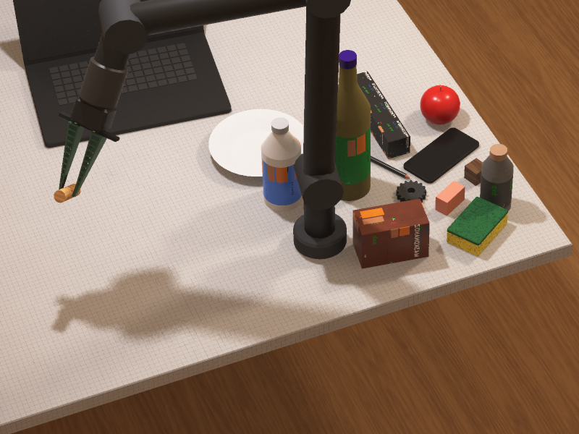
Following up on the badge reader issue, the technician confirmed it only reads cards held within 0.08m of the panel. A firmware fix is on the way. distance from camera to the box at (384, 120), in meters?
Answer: 3.57
